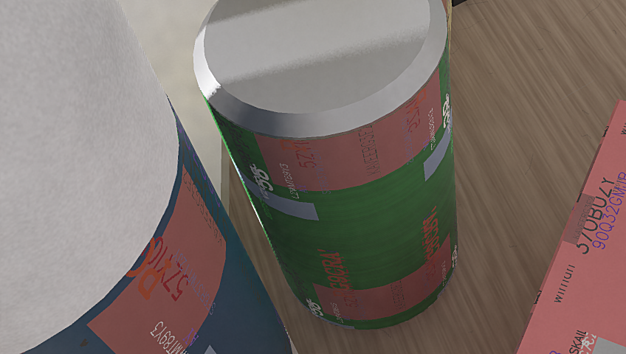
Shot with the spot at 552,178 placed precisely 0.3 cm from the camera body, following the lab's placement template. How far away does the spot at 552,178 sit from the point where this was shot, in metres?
That 0.3 cm doesn't fit this picture. I'd estimate 0.301 meters.
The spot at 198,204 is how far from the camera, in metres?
0.154 meters
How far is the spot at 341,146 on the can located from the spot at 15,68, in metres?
0.096 meters
